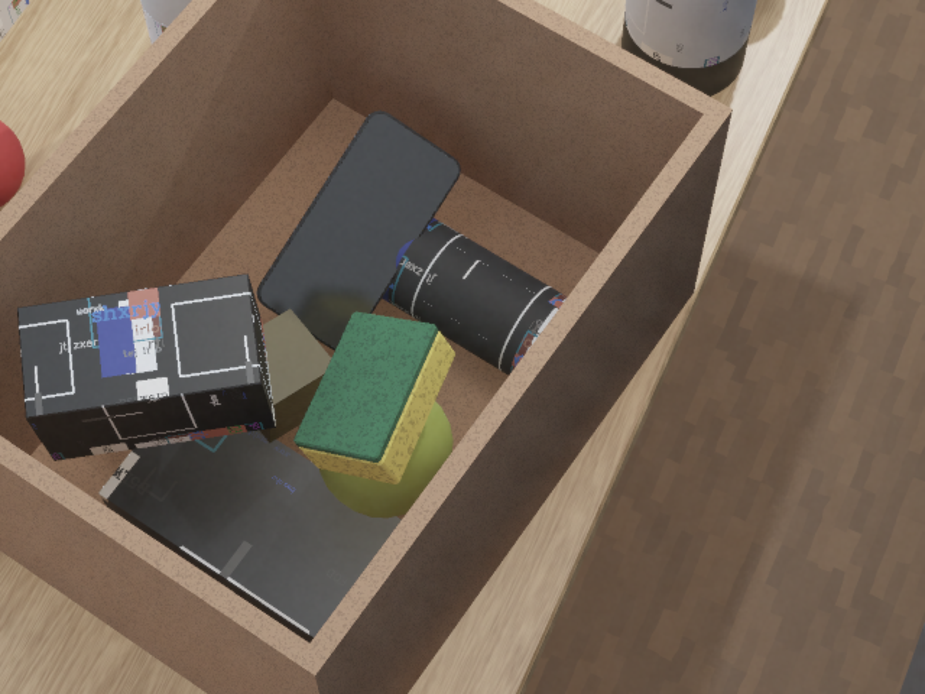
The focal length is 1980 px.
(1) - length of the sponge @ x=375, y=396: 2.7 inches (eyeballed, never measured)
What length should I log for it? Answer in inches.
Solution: 3.7 inches.
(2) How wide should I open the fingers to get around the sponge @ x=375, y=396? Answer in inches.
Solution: 2.5 inches.
